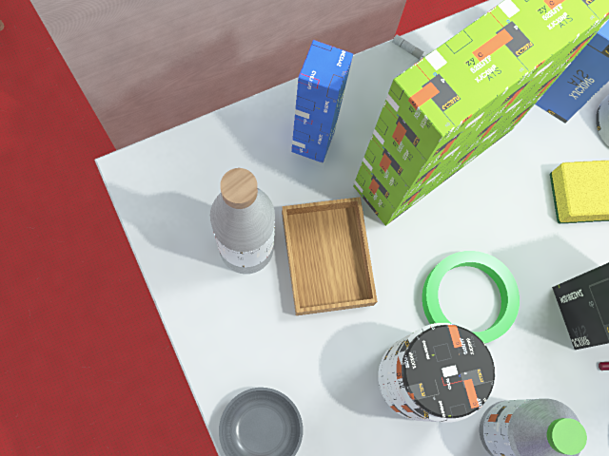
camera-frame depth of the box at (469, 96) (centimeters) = 56.9
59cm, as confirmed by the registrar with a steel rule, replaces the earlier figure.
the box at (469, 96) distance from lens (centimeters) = 59
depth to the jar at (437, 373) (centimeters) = 68.1
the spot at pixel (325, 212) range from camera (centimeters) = 85.9
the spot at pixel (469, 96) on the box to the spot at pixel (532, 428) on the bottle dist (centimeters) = 31.5
